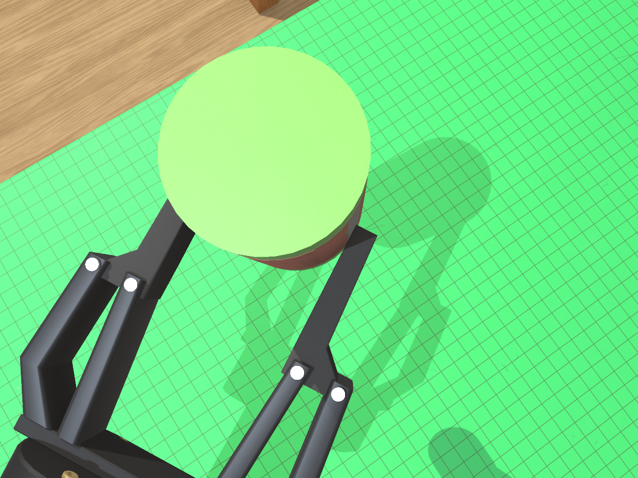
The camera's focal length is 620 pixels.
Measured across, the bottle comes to 53 mm.
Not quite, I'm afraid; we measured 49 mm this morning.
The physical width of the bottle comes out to 49 mm.
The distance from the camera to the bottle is 141 mm.
